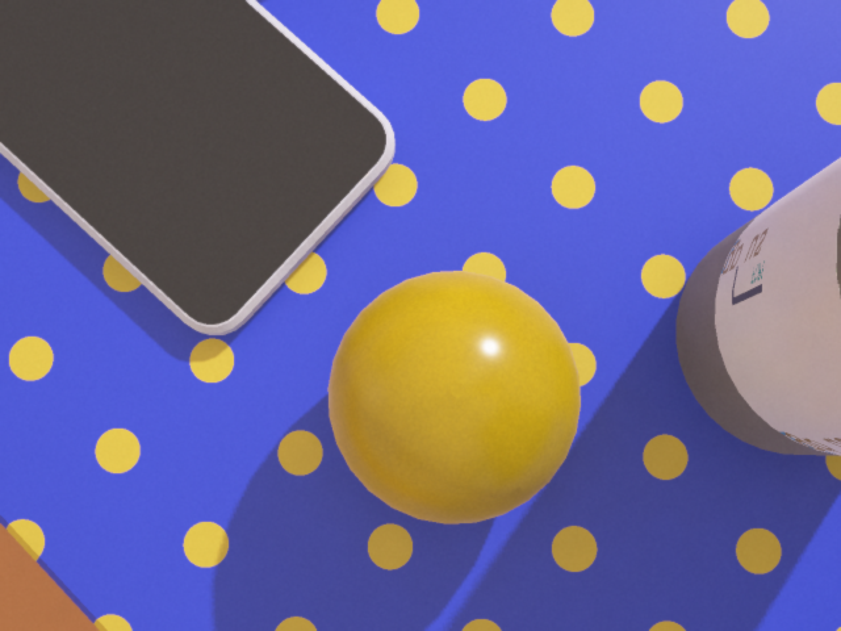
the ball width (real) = 5 cm
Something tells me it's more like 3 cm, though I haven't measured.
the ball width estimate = 5 cm
